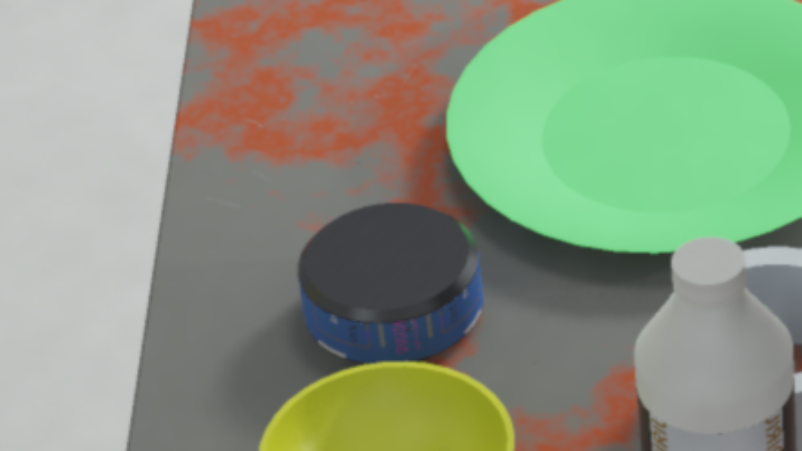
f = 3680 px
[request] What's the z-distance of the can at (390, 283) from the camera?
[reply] 1.7 meters
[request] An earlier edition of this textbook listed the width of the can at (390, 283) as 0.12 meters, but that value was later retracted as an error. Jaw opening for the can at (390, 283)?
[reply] 0.08 meters
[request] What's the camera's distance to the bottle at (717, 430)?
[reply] 1.52 meters
